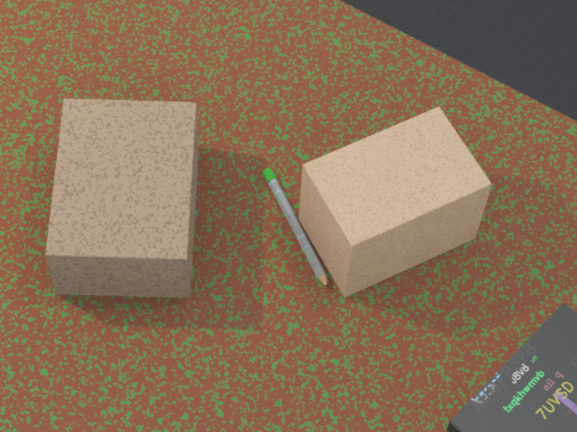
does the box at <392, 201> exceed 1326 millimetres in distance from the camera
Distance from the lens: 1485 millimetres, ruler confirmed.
Yes
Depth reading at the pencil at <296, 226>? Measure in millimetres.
1598
